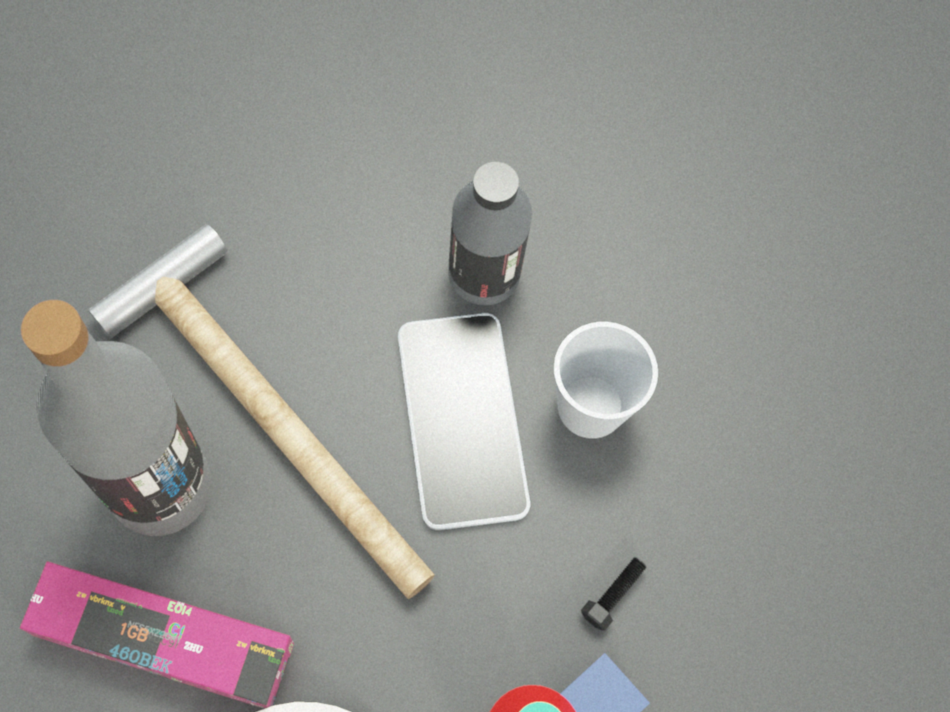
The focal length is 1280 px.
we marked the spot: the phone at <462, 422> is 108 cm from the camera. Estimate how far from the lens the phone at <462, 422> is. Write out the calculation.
Distance = 108.0 cm (as stated)
So the depth is 108.0 cm.
